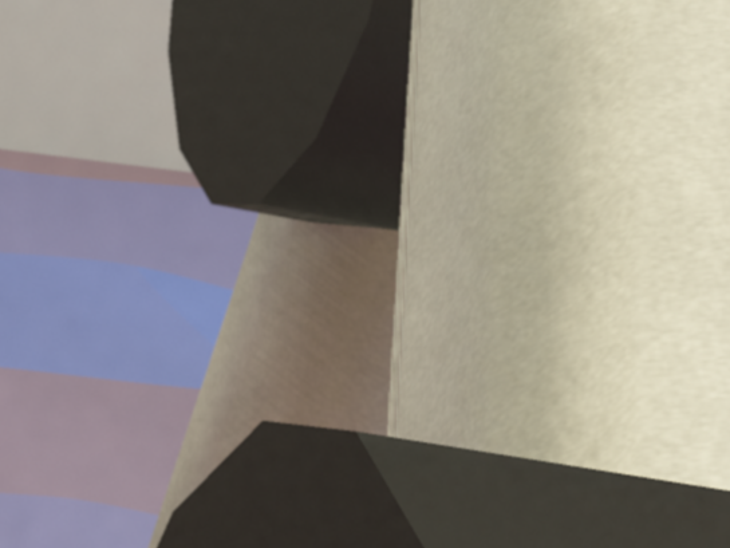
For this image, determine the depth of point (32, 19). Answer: Approx. 85.9 cm
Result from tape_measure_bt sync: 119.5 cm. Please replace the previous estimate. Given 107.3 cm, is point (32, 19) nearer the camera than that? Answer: Nope
